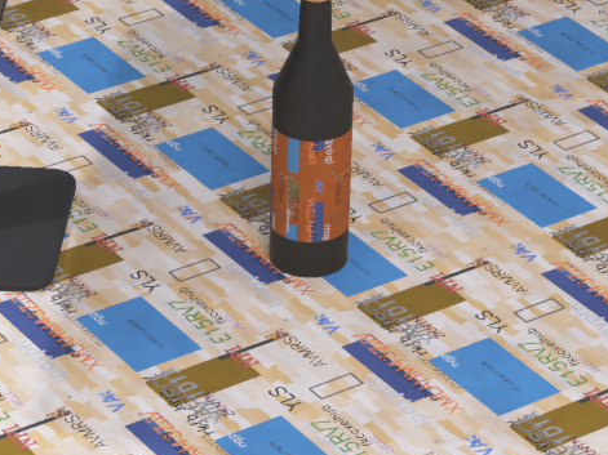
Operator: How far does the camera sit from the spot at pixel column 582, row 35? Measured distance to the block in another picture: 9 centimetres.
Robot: The z-distance from the camera to the spot at pixel column 582, row 35 is 343 centimetres.
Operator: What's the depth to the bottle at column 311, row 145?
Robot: Measured from the camera, the bottle at column 311, row 145 is 292 centimetres away.
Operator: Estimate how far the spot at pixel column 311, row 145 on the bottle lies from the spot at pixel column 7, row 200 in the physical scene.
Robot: The 3D distance between the spot at pixel column 311, row 145 on the bottle and the spot at pixel column 7, row 200 comes to 35 centimetres.
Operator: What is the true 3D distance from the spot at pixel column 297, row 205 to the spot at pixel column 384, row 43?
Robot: Straight-line distance, the spot at pixel column 297, row 205 to the spot at pixel column 384, row 43: 50 centimetres.
